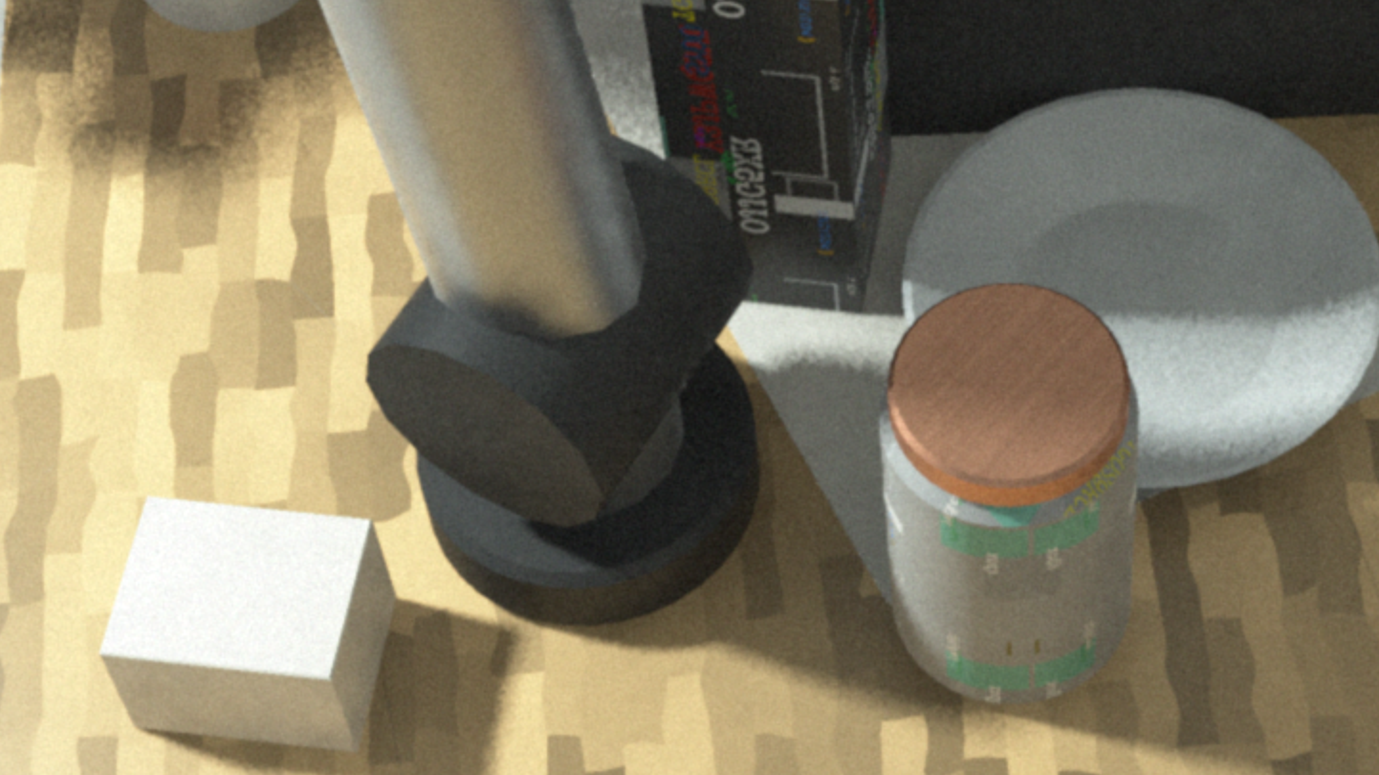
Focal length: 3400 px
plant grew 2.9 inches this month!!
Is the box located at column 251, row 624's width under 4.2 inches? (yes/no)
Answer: Yes
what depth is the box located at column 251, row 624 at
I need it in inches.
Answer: 44.4 inches
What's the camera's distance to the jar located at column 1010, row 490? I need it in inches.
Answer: 41.1 inches
